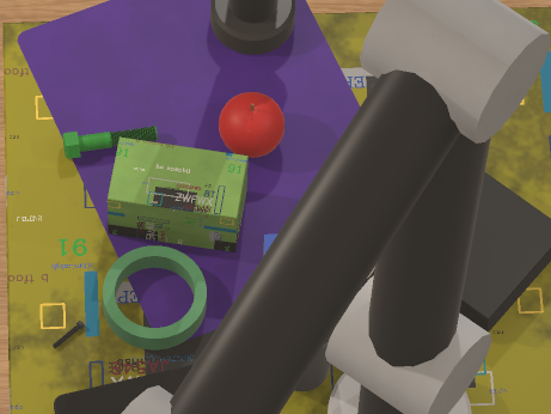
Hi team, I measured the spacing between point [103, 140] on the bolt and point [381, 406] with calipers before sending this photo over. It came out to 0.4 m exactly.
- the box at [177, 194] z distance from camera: 3.4 m.
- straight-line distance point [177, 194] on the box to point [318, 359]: 0.2 m.
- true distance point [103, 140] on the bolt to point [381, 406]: 0.4 m.
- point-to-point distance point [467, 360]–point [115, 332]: 0.4 m.
